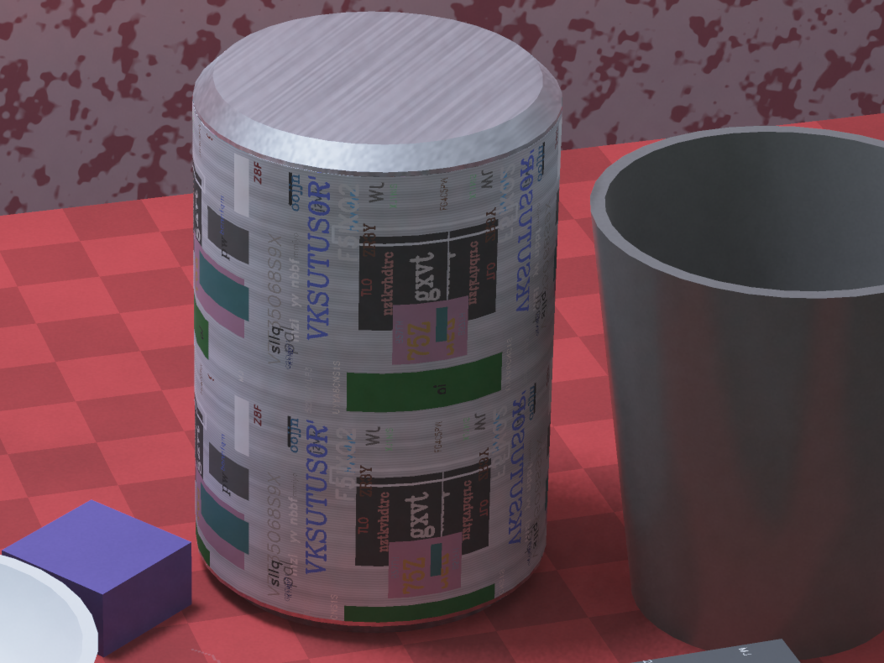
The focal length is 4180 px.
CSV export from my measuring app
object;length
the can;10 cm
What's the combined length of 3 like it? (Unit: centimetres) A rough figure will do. 30
